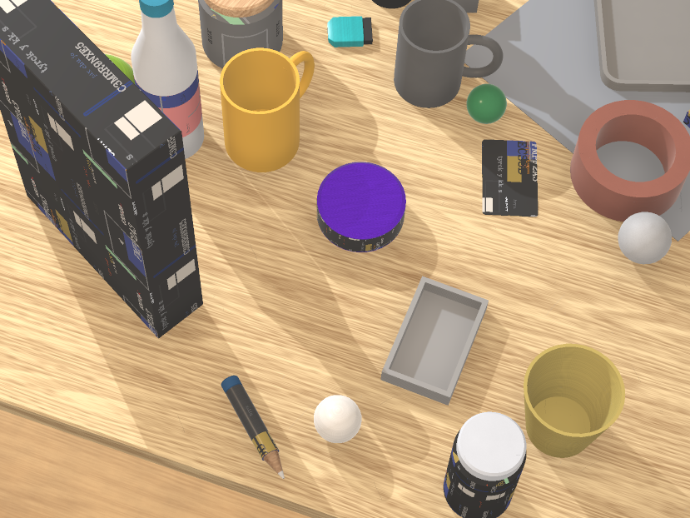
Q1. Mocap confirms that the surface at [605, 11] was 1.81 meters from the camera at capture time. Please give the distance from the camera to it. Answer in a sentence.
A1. The surface at [605, 11] is at a depth of 1.81 meters.

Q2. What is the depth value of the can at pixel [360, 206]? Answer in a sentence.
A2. Measured from the camera, the can at pixel [360, 206] is 1.64 meters away.

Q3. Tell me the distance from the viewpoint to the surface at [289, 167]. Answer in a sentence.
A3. The distance between the lens and the surface at [289, 167] is 1.7 meters.

